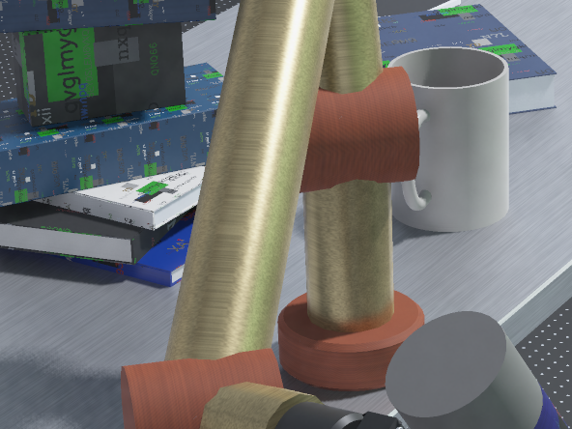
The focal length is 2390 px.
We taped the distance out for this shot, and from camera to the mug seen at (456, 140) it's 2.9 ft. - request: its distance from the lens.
2.9 ft
